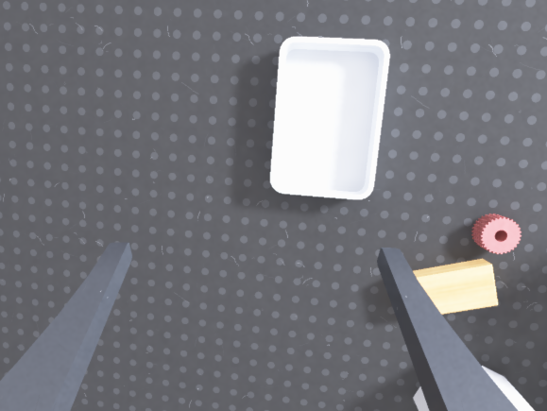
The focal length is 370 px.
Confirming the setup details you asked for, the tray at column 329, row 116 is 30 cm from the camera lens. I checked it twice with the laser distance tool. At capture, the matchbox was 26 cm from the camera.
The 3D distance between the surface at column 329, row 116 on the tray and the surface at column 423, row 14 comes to 10 cm.
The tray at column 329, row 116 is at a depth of 30 cm.
